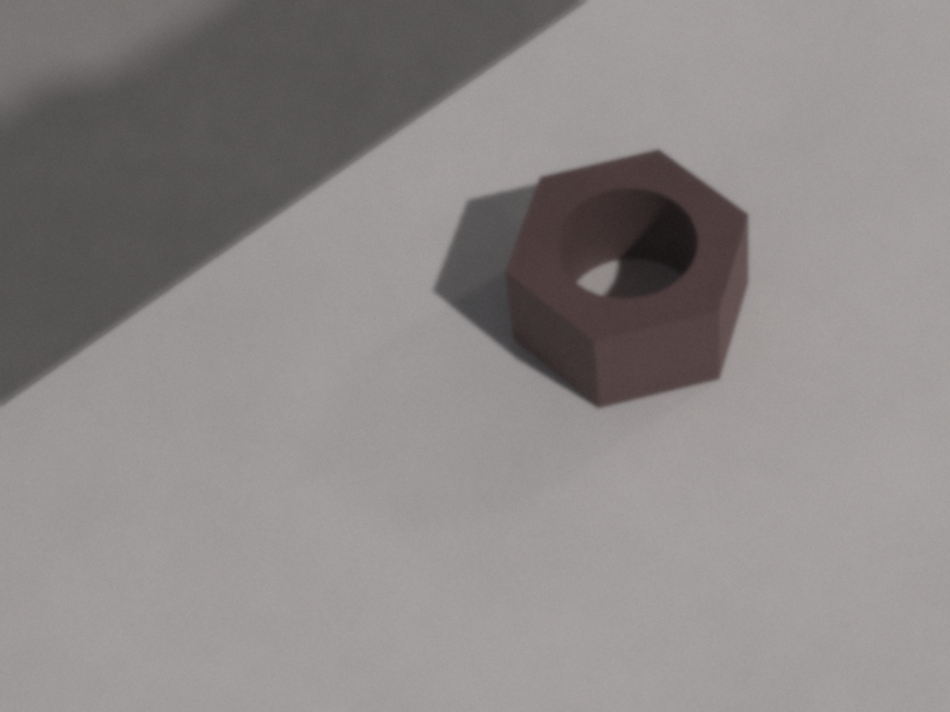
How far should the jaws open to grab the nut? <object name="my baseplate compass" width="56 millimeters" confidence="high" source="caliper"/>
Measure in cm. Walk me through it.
Depth ≈ 46.7 cm
Endpoints: (509, 306), (748, 251)
Apparent size = √((748 − 509)² + (306 − 251)²) = 245 px
Focal length ≈ 2640 px
True size = depth × apparent size / focal length = 46.7 × 245 / 2640 = 4.3 cm
